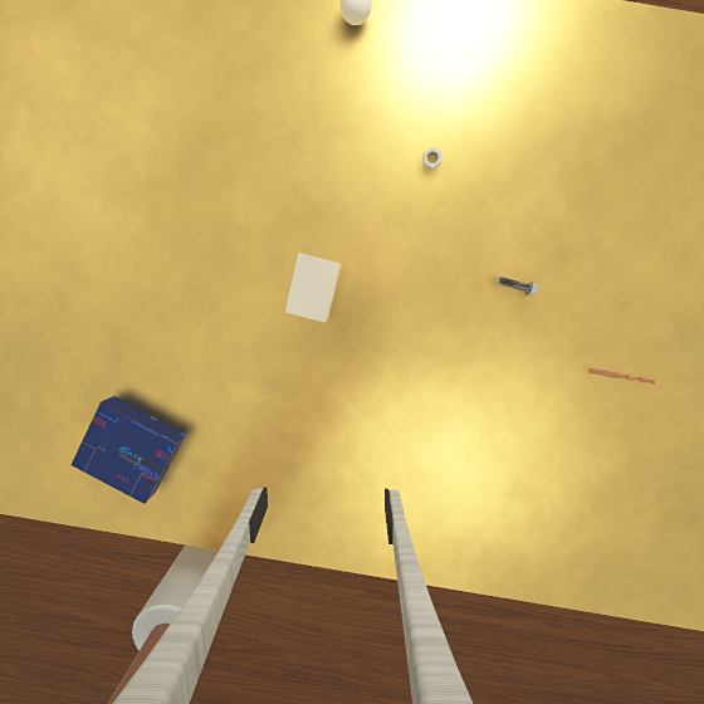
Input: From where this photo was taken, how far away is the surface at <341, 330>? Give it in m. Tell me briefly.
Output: The surface at <341, 330> sits 0.404 m from the camera.
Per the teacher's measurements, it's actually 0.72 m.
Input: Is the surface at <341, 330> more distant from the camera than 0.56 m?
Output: yep
